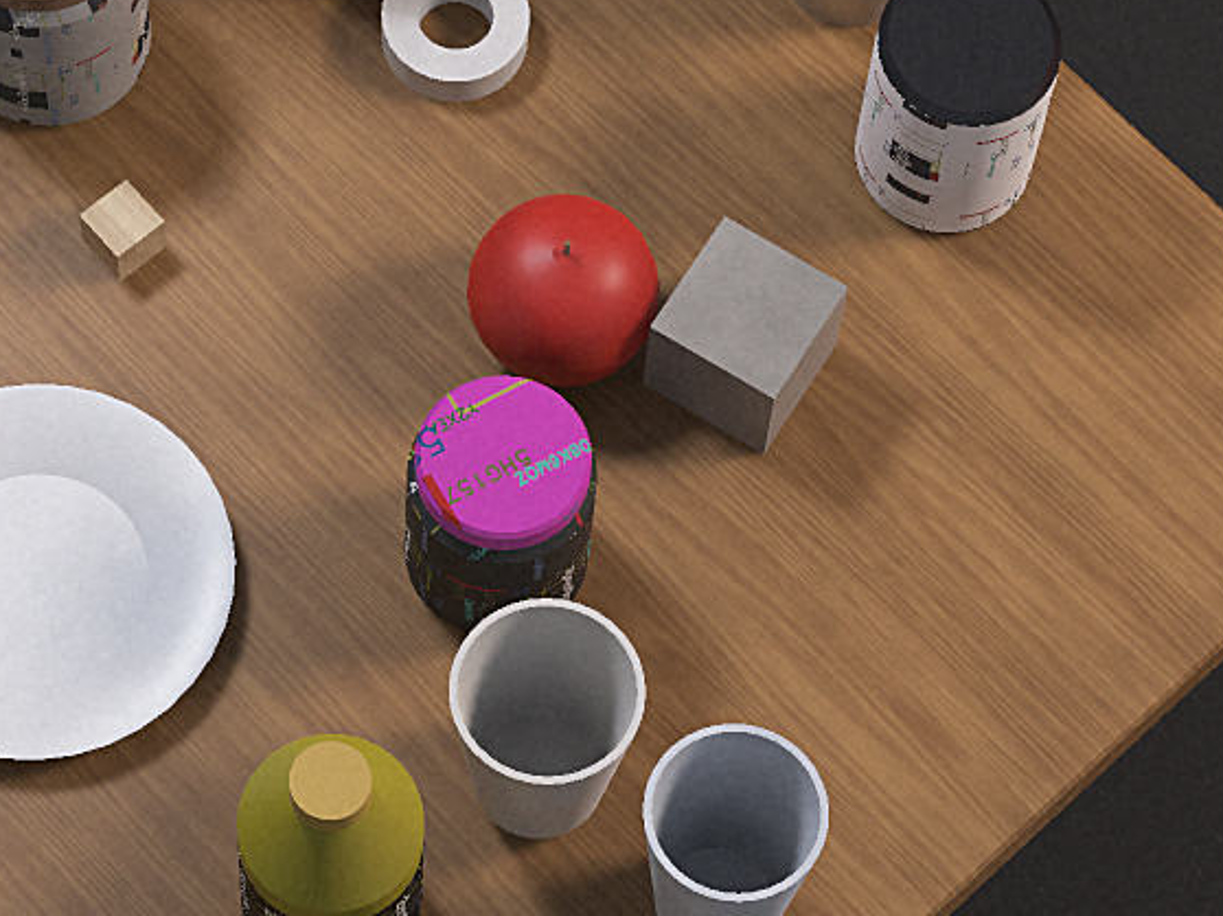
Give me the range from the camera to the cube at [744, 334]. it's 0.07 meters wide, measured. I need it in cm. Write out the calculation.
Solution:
Actual size ≈ 7.0 cm (as stated)
Opposite edges: (673, 293), (814, 376)
Apparent size = √((814 − 673)² + (376 − 293)²) = 164 px
Focal length ≈ 5280 px
Distance from the camera = focal length × actual size / apparent size = 5280 × 7.0 / 164 = 225.4 cm
